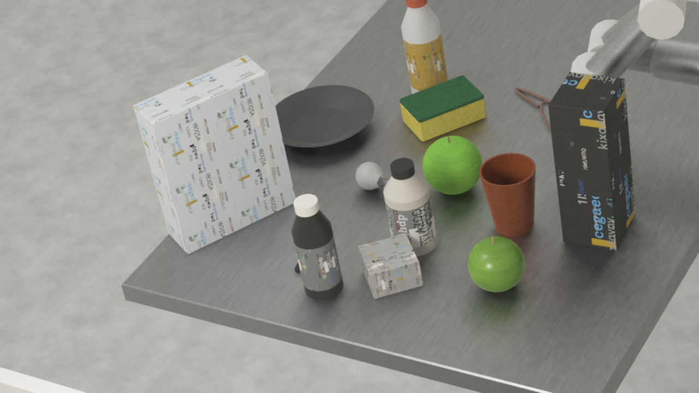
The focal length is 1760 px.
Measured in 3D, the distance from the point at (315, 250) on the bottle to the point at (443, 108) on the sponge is 0.38 metres.
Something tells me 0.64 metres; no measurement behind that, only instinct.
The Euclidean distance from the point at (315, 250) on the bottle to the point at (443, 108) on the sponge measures 0.38 metres.
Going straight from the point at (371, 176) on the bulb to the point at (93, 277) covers 1.55 metres.
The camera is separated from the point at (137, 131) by 4.24 metres.
